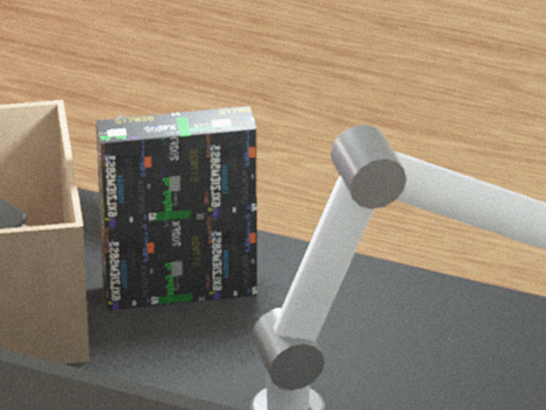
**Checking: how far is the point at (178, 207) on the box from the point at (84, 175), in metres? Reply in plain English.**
Roughly 1.97m.

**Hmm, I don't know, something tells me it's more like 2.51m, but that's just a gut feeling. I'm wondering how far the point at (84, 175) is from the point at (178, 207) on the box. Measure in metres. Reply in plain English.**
Around 1.97m, point to point.

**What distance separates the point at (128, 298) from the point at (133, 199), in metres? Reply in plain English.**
Straight line: 0.16m.

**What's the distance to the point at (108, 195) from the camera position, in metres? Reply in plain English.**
The camera is 3.74m from the point at (108, 195).

